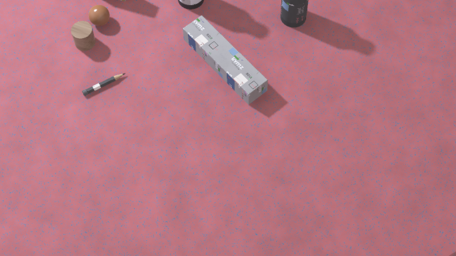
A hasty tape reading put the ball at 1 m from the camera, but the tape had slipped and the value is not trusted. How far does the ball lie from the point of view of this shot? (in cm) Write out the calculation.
Actual size ≈ 3.9 cm
Endpoints: (88, 15), (109, 15)
Size in the image = 109 − 88 = 21 px
Focal length ≈ 850 px
Distance from the camera = focal length × actual size ÷ size in the image = 850 × 3.9 ÷ 21 = 157.9 cm
